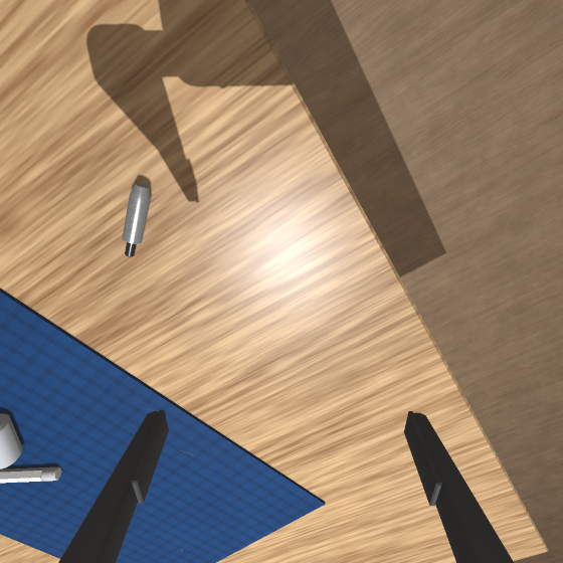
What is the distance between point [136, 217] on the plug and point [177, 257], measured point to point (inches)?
Roughly 1.4 in in a straight line.
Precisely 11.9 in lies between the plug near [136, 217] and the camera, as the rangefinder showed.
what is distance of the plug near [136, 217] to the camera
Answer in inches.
No need to estimate: it's 11.9 in.
